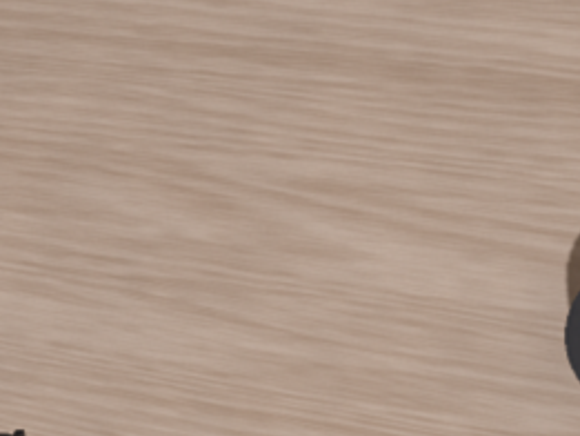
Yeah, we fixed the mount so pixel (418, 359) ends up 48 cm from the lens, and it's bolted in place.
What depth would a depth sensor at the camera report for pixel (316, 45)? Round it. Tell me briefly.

It's 52 cm away.

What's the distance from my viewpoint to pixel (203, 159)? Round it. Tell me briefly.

It's 54 cm away.

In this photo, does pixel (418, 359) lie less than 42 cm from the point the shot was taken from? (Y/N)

N.

